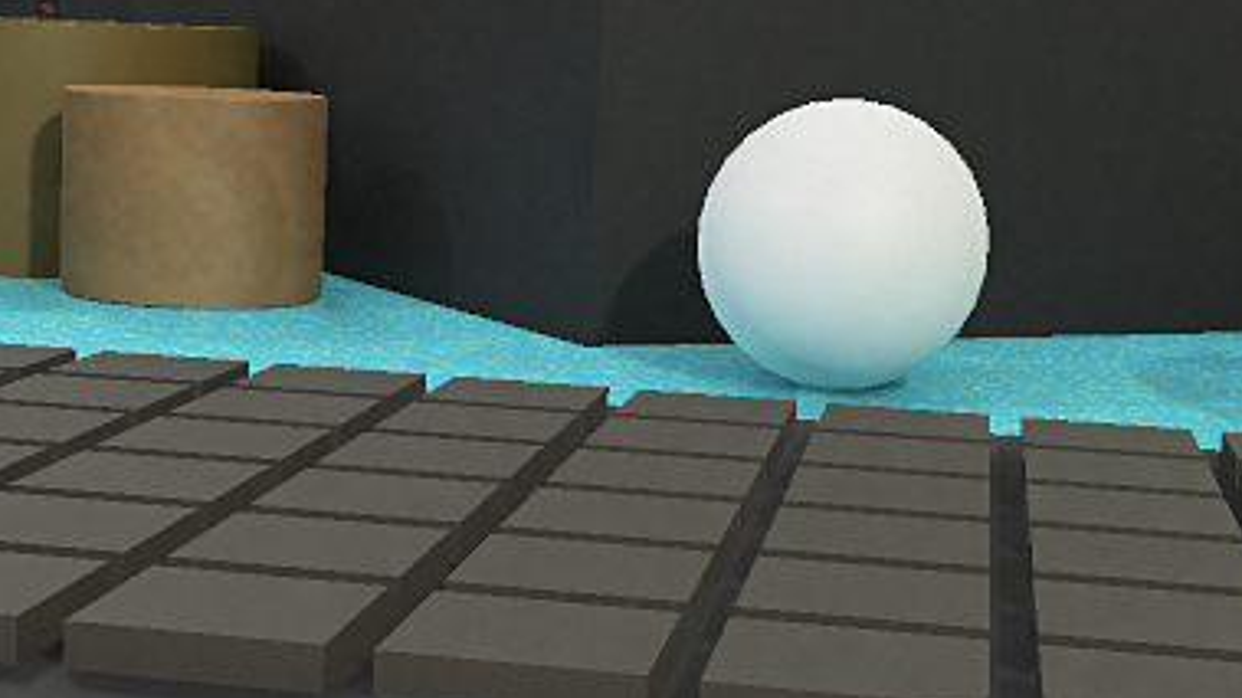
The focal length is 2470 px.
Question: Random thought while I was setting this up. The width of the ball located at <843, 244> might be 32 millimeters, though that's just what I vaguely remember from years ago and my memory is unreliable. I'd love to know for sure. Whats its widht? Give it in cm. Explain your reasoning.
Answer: Distance from the camera ≈ 35.7 cm
Opposite edges: (739, 346), (943, 142)
Span in pixels = √((943 - 739)² + (346 - 142)²) = 288 px
Real span = distance from the camera · span in pixels / focal length = 35.7 · 288 / 2470 = 4.2 cm
